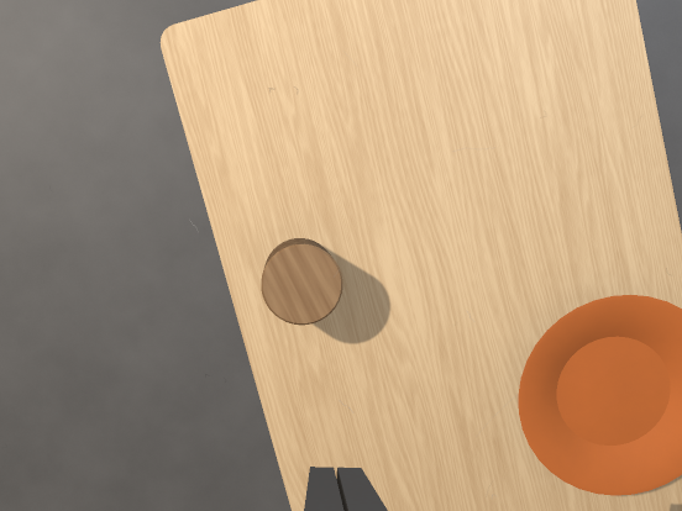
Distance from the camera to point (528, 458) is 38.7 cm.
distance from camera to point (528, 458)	38.7 cm
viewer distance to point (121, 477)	36.5 cm
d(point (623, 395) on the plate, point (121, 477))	31.8 cm
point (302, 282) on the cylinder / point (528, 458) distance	19.4 cm
